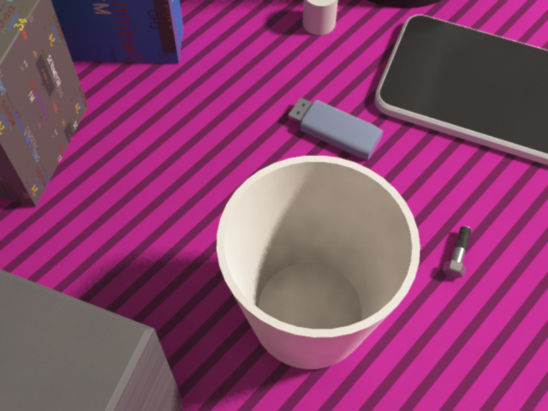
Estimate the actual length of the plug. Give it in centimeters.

5.2cm

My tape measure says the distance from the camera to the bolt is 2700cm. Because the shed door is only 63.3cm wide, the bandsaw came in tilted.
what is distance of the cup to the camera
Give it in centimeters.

36.1cm

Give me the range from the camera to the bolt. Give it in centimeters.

That 2700cm doesn't fit this picture. I'd estimate 36.4cm.

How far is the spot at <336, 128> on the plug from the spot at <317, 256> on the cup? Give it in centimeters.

7.9cm

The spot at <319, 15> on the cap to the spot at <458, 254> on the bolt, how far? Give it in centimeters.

16.4cm

